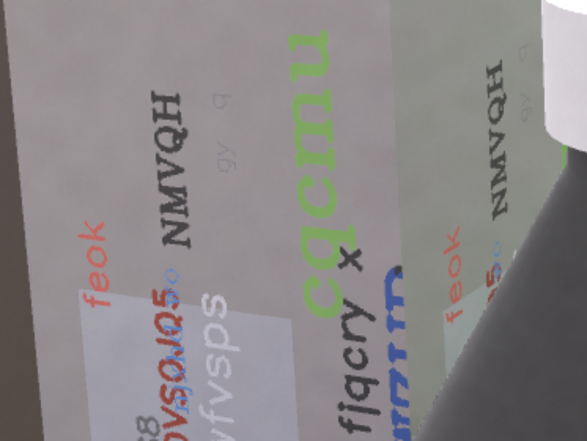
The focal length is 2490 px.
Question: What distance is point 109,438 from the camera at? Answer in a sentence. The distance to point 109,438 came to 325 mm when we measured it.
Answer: Along the camera's viewing axis, point 109,438 is 325 mm out.

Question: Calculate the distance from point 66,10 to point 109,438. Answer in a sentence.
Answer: The vector from point 66,10 to point 109,438 has a length of 57 mm.

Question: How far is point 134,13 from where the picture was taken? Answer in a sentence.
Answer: Point 134,13 sits 304 mm from the camera.

